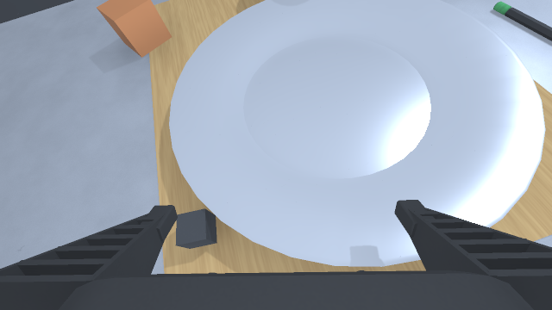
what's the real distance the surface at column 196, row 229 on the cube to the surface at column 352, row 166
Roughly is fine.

Roughly 11 cm.

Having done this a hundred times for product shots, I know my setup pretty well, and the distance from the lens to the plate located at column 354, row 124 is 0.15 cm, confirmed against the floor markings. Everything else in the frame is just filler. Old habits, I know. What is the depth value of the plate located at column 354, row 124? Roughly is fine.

0.15 cm can't be right. It looks like about 17 cm.

